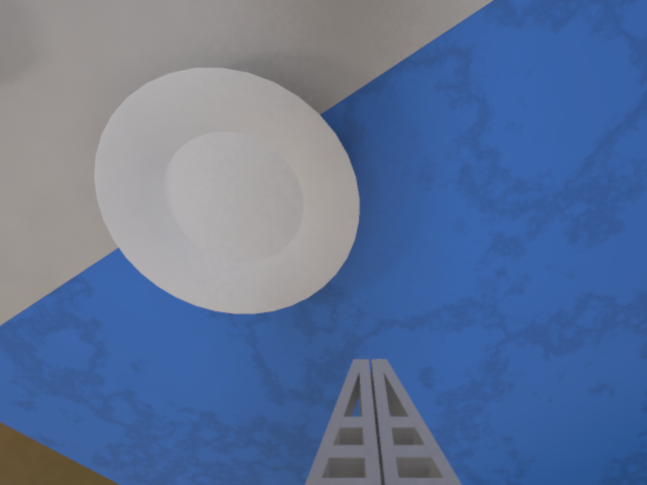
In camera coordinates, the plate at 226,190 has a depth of 23 centimetres.
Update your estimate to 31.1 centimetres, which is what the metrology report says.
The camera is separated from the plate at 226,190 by 31.1 centimetres.
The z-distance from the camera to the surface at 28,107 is 29.4 centimetres.
